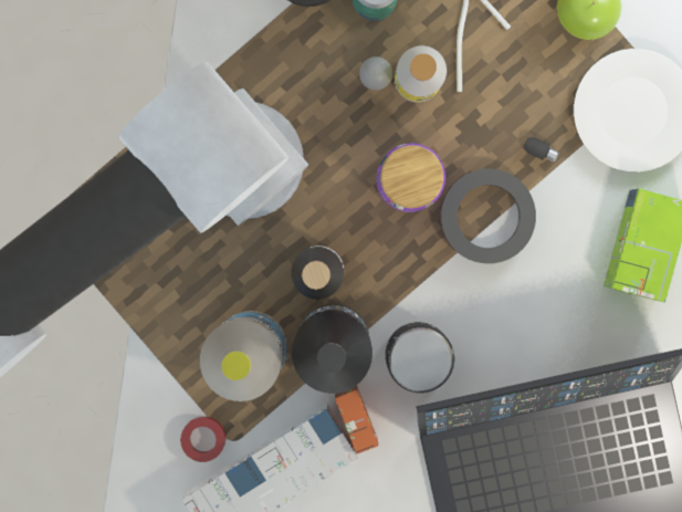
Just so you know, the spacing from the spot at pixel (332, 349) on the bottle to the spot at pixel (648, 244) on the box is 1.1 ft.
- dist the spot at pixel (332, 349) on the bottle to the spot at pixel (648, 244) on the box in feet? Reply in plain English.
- Straight line: 1.1 ft.
